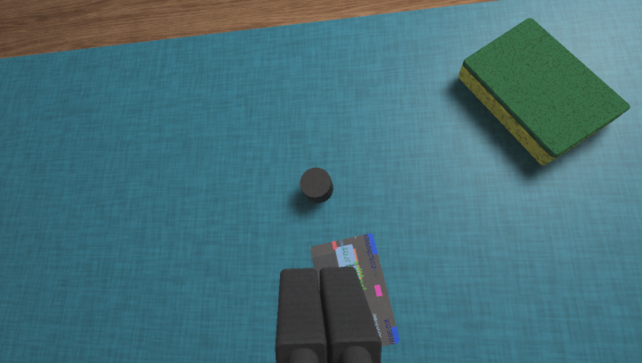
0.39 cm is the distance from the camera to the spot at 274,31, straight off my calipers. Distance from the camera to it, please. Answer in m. That 0.39 cm doesn't fit this picture. I'd estimate 0.391 m.
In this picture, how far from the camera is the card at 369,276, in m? ~0.306 m
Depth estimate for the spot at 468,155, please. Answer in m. ~0.325 m
